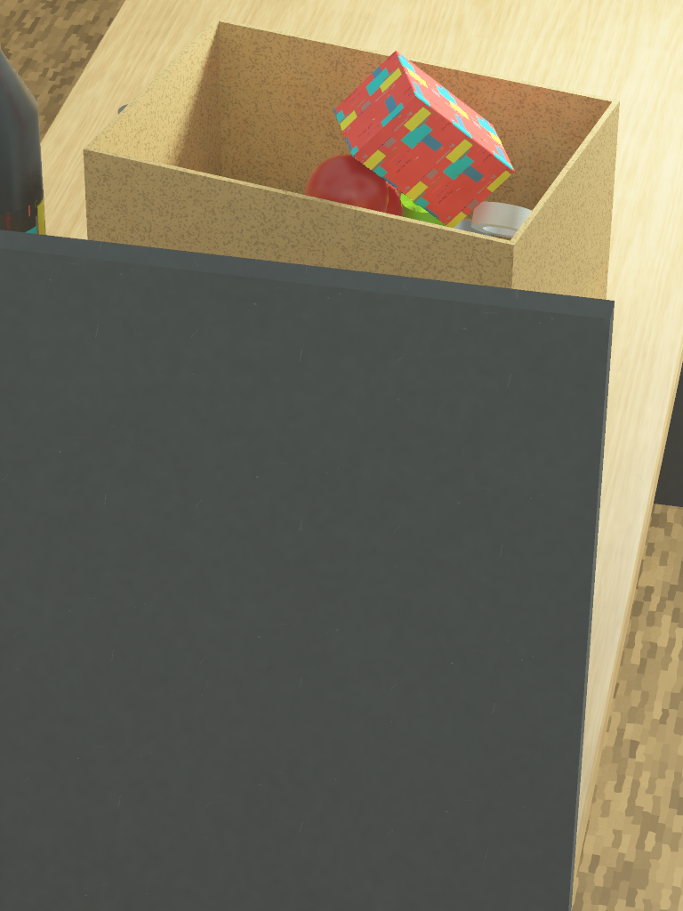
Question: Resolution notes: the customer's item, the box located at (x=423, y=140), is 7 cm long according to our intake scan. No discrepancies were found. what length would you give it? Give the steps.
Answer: True span = 7.0 cm (your figure)
So the length is 7.0 cm.
